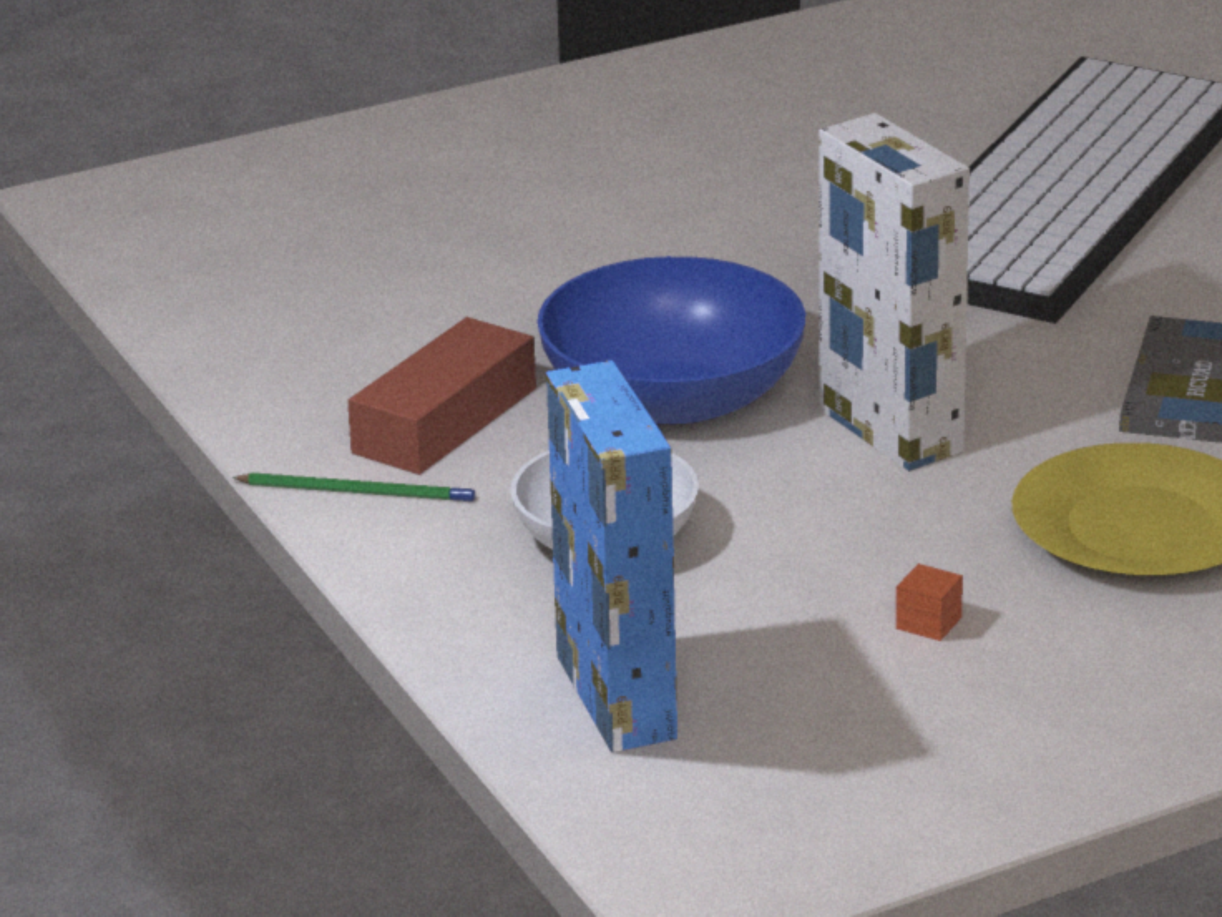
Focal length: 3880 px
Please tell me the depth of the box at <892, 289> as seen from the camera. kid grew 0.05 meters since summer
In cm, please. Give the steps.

Physical size ≈ 19.6 cm
Opposite edges: (894, 125), (894, 460)
Size in the image = 460 - 125 = 335 px
Distance = focal length * physical size / size in the image = 3880 * 19.6 / 335 = 227.0 cm
